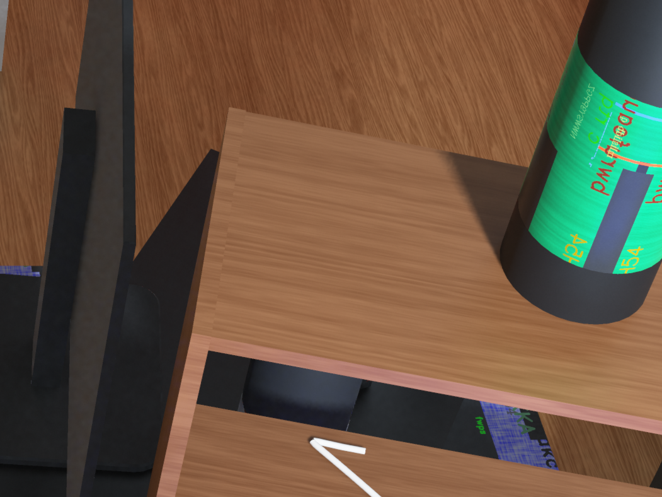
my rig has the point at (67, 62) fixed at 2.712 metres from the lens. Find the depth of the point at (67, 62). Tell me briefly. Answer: It's 2.712 metres, as stated.
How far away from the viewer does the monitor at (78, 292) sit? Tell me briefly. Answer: 1.24 metres.
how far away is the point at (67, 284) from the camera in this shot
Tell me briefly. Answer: The camera is 1.255 metres from the point at (67, 284).
